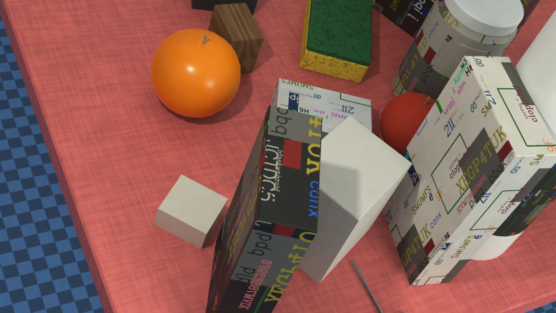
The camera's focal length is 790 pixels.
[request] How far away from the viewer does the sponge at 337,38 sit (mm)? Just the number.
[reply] 776
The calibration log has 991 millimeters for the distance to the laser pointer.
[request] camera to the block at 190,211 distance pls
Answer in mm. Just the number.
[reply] 614
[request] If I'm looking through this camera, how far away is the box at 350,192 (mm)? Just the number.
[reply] 573
